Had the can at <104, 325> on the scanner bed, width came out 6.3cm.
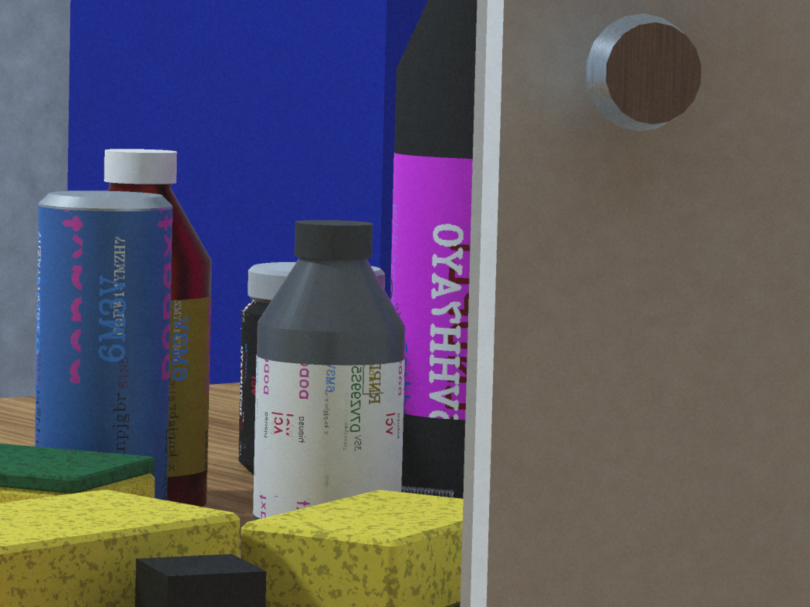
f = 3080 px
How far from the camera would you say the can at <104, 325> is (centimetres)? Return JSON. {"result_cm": 146}
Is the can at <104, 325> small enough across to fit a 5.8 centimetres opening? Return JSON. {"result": false}
